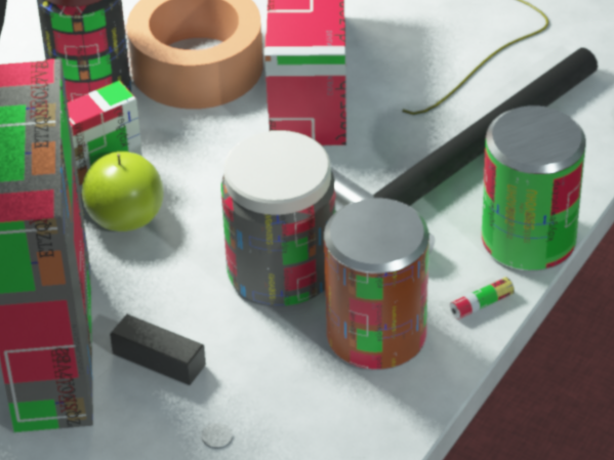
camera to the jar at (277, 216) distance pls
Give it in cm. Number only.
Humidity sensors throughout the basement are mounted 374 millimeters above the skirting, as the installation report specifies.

142

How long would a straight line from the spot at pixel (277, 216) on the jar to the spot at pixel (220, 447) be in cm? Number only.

17

